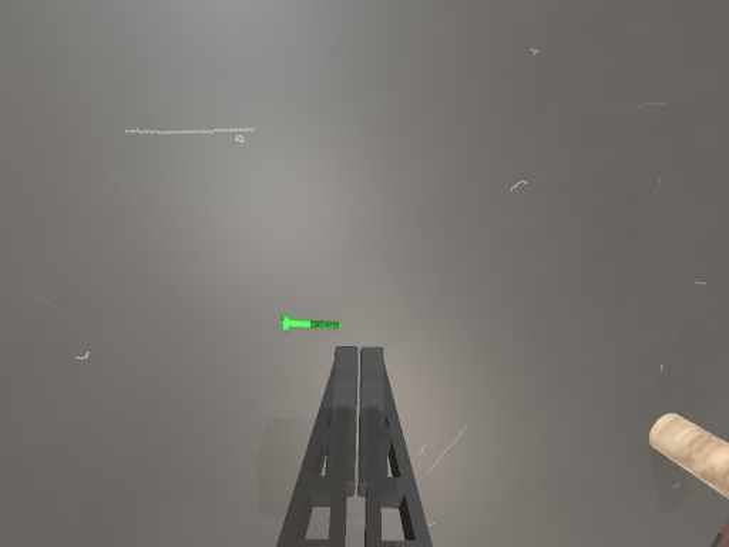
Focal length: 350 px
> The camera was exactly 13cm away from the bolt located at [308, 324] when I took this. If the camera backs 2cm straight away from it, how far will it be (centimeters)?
15cm
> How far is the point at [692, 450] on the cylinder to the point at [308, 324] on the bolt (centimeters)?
21.3cm
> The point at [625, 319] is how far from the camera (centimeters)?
17.7cm
